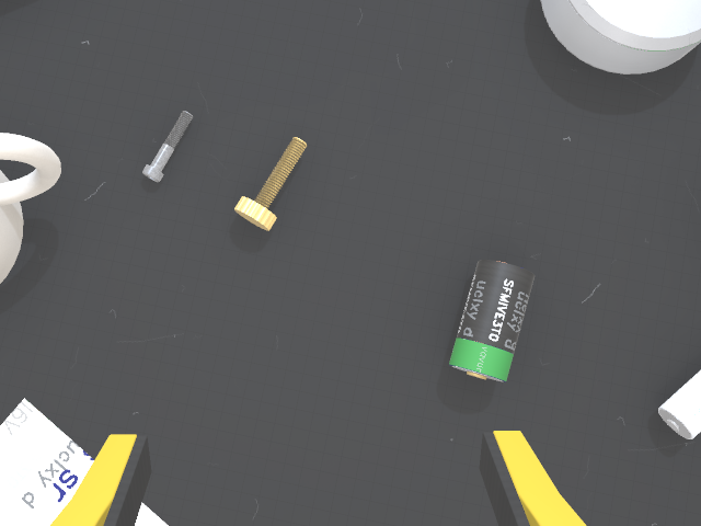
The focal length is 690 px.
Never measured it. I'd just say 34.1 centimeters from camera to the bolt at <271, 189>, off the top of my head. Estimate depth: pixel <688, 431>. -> 31.2 centimeters.
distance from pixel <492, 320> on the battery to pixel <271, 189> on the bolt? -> 11.6 centimeters.
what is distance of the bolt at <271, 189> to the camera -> 32.1 centimeters.
